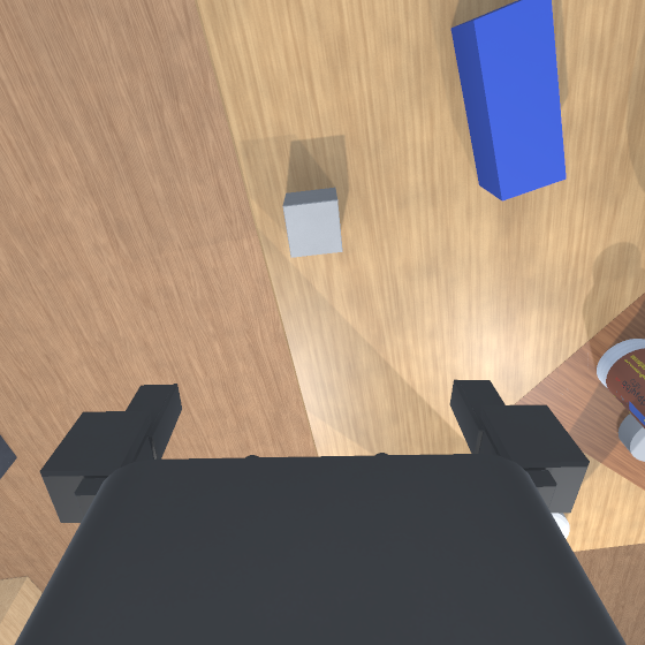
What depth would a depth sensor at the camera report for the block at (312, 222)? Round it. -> Approx. 29 centimetres.
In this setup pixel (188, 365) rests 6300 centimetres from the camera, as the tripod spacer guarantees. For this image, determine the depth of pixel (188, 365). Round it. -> 6300 centimetres can't be right. It looks like about 147 centimetres.
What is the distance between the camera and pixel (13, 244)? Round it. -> Approx. 125 centimetres.
